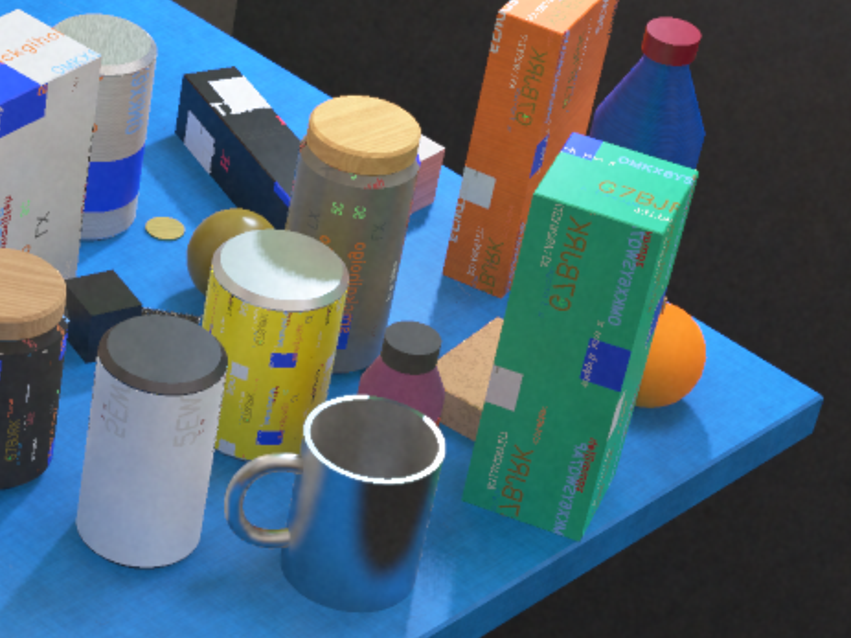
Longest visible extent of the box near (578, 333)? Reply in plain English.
The longest visible dimension of the box near (578, 333) is 0.2m.
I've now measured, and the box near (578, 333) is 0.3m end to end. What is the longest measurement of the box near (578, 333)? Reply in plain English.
The overall length of the box near (578, 333) works out to 0.3m.
